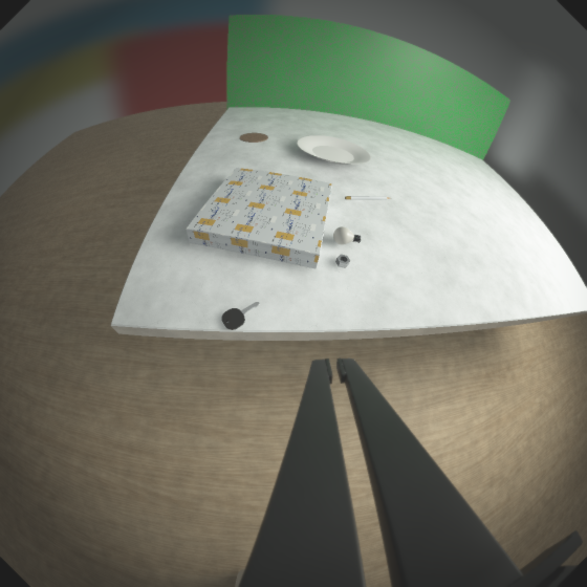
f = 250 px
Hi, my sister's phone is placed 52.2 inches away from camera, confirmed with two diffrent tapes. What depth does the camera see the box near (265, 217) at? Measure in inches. 14.9 inches
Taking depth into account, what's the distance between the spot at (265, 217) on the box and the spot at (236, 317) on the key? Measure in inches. 6.8 inches
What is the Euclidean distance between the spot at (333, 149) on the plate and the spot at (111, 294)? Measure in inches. 45.9 inches
